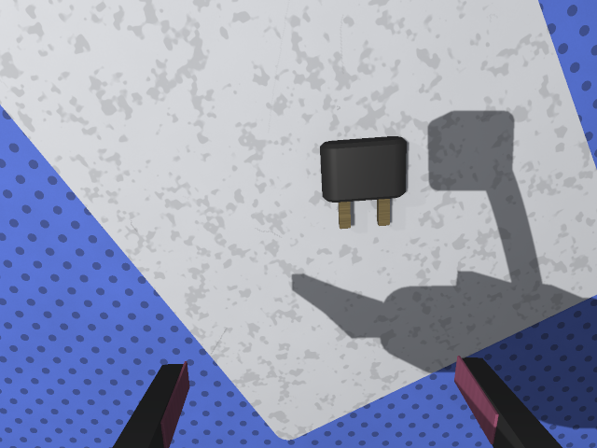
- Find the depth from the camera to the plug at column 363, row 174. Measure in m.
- 0.21 m
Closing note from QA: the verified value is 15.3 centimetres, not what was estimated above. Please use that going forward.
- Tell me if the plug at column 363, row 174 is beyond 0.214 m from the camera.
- no
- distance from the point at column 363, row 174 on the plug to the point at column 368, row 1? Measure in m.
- 0.062 m
